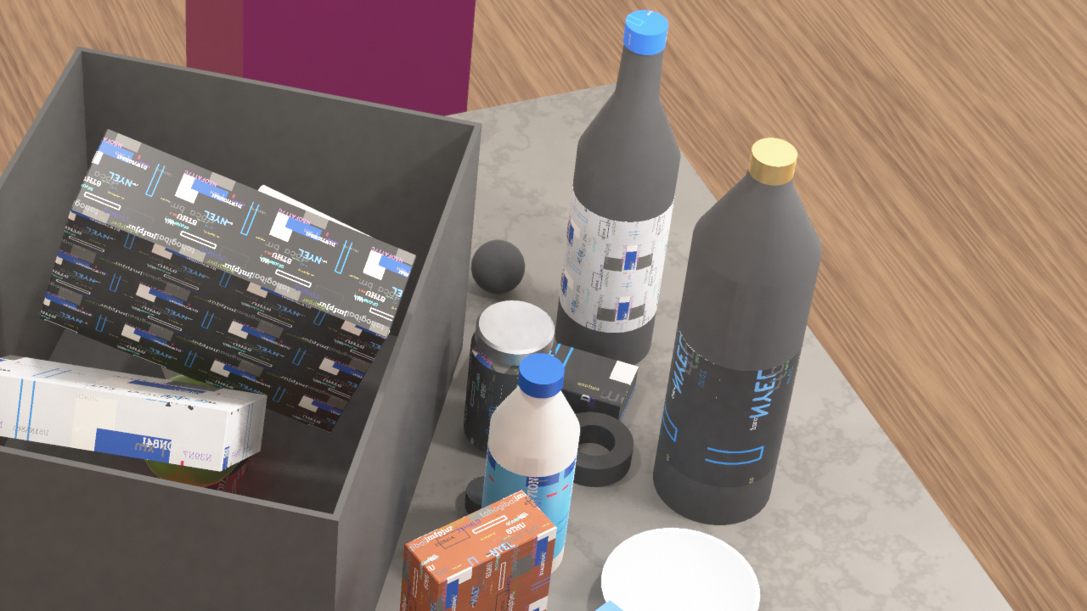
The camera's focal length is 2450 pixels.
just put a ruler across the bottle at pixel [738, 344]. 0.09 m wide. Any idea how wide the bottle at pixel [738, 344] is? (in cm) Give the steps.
Real size ≈ 9.0 cm, as given
Answer: 9.0 cm
